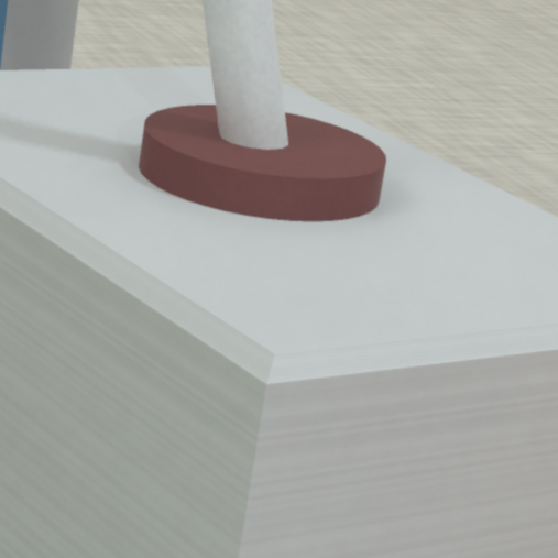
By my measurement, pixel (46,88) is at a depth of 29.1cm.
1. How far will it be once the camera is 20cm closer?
9.1cm
